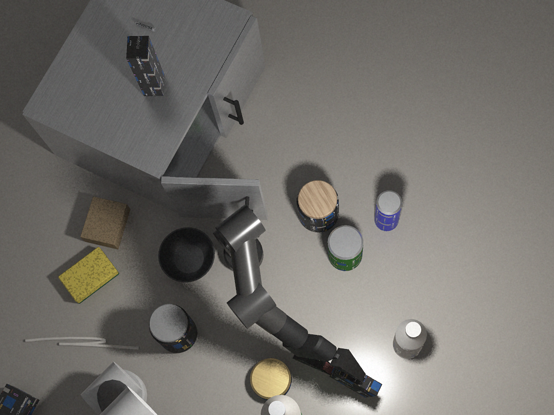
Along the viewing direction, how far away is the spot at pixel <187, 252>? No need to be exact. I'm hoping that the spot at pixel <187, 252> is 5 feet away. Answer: 7 feet.
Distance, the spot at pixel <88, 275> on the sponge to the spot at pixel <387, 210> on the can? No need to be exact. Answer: 2 feet.
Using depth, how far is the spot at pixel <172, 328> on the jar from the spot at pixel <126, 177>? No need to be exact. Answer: 1 foot.
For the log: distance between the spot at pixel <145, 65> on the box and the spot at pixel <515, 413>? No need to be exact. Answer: 3 feet.
